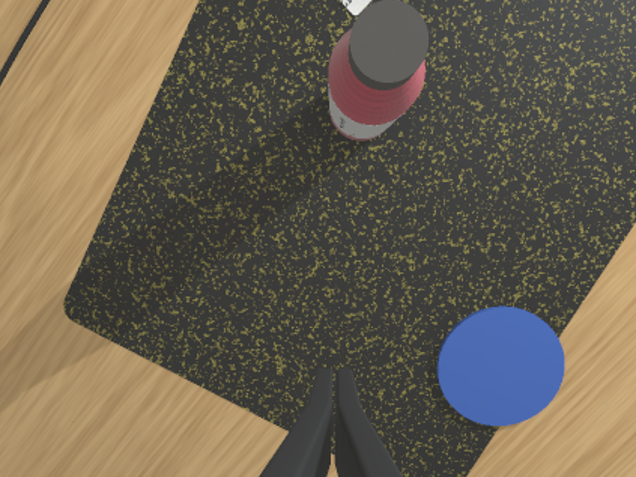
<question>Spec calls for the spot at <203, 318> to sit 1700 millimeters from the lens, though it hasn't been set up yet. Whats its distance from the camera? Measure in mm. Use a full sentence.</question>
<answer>Relative to the camera, the spot at <203, 318> sits at a depth of 307 millimeters.</answer>
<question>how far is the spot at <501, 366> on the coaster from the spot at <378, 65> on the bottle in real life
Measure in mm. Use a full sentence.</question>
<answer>From the spot at <378, 65> on the bottle to the spot at <501, 366> on the coaster it is 255 millimeters.</answer>
